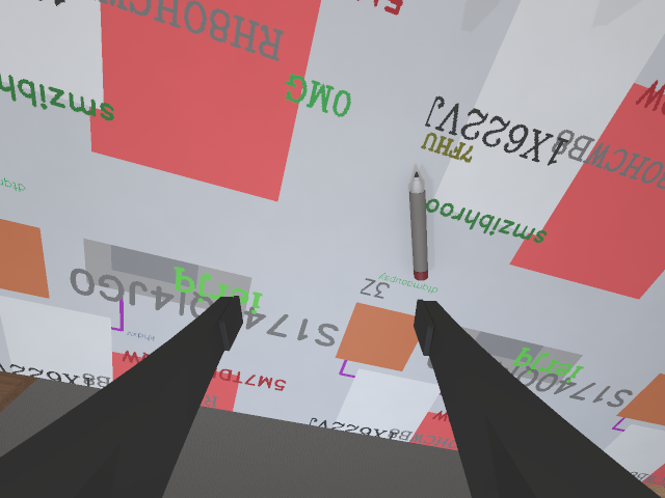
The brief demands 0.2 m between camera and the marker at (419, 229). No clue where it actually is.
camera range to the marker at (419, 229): 0.25 m.
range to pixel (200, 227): 0.26 m.
